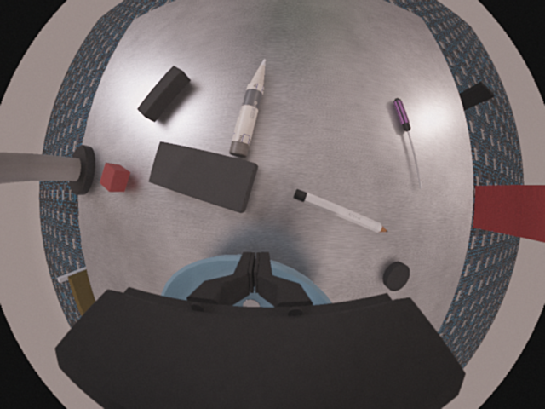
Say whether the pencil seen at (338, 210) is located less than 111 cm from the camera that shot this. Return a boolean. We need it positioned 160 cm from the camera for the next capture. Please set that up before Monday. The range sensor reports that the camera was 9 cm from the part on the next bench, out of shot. true
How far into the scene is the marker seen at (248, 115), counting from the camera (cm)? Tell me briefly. Along the camera's viewing axis, the marker seen at (248, 115) is 16 cm out.
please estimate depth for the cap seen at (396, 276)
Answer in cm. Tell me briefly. The camera sees the cap seen at (396, 276) at a depth of 17 cm.
